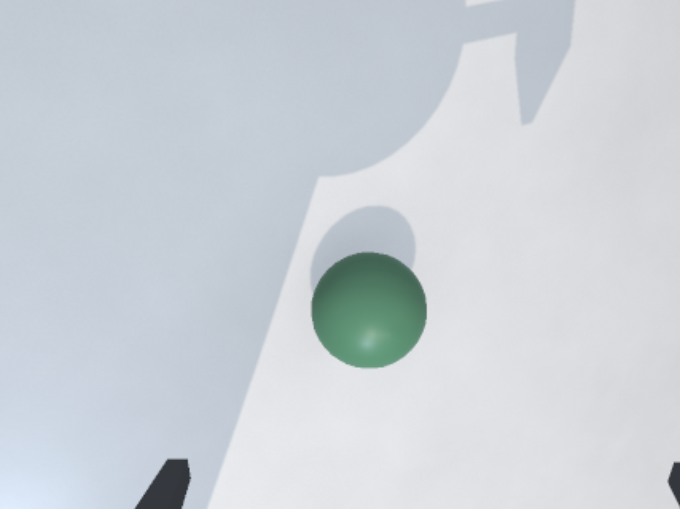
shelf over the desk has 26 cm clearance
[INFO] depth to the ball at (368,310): 18.8 cm
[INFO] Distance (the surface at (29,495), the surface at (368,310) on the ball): 13 cm
